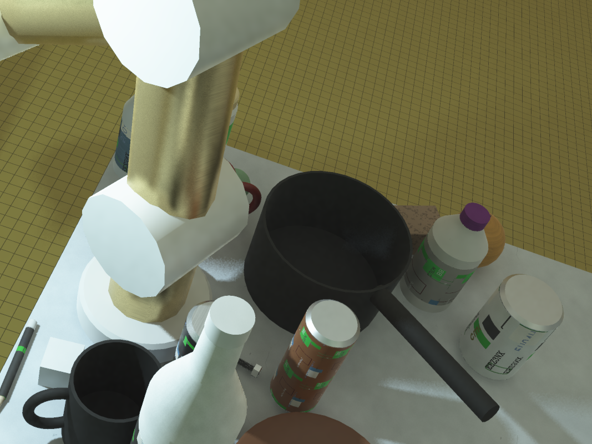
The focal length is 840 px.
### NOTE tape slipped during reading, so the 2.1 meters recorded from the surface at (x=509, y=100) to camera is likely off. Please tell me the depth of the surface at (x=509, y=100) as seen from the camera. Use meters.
2.424 meters.

